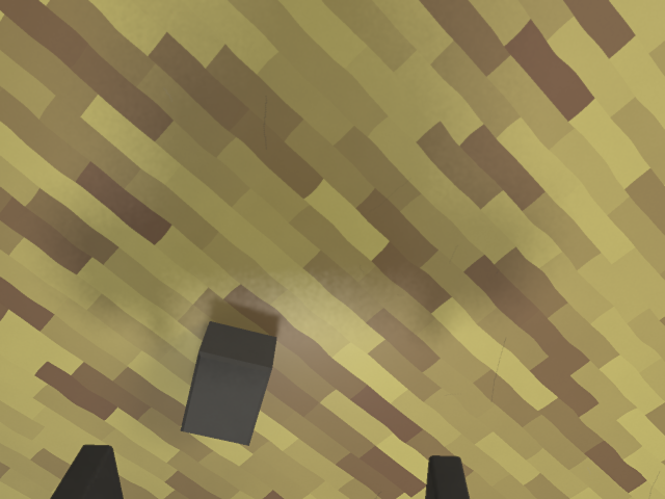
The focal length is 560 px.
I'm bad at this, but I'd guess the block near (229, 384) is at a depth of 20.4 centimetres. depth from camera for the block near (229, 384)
17.6 centimetres
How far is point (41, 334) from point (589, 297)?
18.6 centimetres
